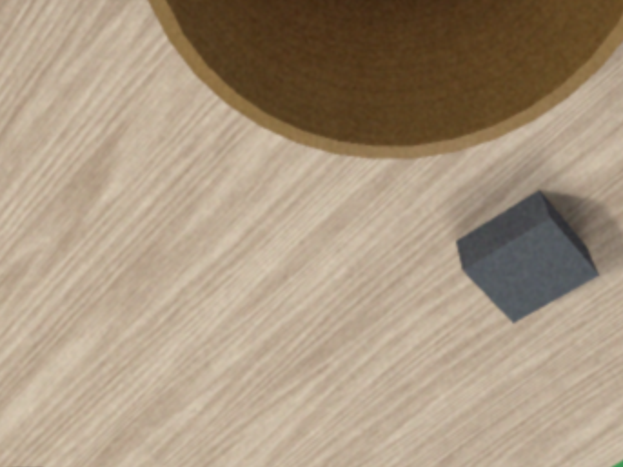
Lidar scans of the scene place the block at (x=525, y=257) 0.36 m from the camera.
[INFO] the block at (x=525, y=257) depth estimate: 0.36 m
